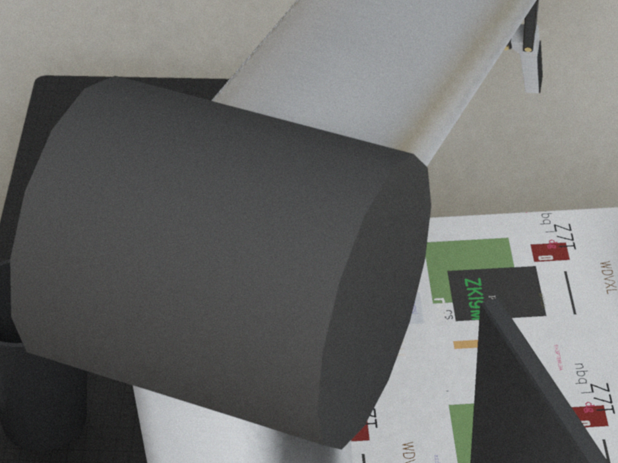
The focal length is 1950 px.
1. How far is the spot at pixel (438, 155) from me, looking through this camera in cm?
Somewhere near 178.5 centimeters.
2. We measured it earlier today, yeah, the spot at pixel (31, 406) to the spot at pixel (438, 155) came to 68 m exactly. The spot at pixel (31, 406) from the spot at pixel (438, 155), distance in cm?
Roughly 68.1 centimeters. The 68 m figure must have the wrong number or unit.
